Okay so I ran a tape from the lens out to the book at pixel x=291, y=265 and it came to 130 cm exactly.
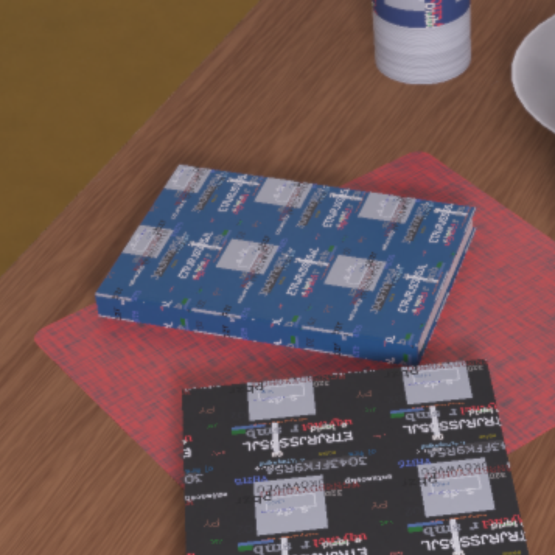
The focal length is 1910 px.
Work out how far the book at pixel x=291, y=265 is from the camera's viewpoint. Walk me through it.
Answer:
Distance ≈ 130.0 cm (your figure)
So the depth is 130.0 cm.
